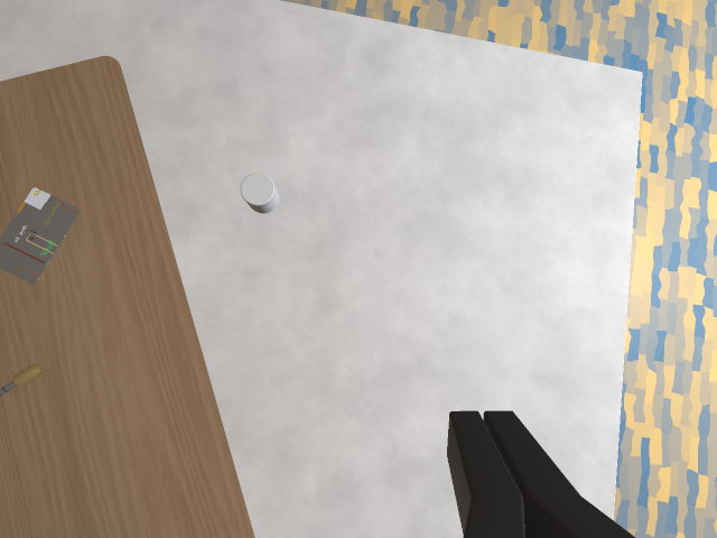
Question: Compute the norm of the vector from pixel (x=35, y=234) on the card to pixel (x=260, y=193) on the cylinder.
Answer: 233 mm

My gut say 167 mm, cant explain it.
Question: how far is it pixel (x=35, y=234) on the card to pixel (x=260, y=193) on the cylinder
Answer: 233 mm

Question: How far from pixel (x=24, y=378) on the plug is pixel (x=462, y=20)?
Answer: 1435 mm

